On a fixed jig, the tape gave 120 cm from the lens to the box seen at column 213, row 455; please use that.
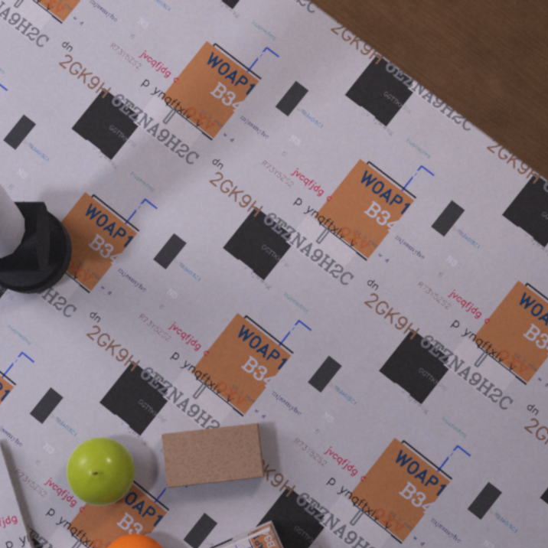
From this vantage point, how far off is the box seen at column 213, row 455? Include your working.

Depth ≈ 120.0 cm (your figure)
There's nothing to calculate: the depth is 120.0 cm.
